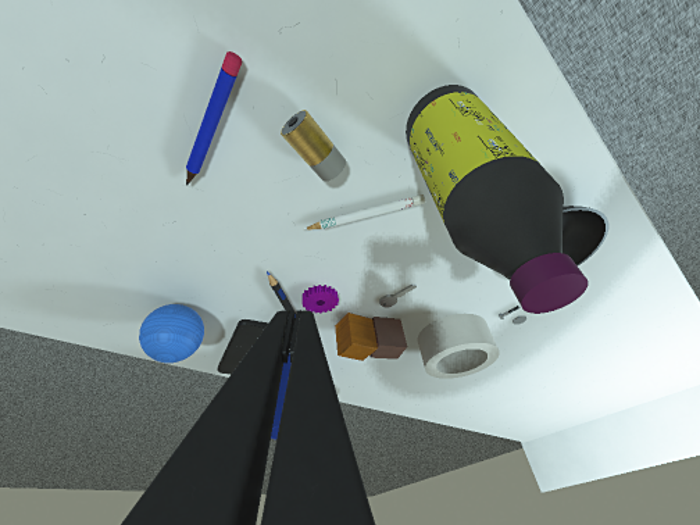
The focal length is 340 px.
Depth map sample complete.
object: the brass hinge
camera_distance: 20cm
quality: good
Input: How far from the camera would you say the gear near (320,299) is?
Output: Roughly 41.2cm from the viewpoint.
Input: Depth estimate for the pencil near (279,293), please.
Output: I'd say 39.8cm.
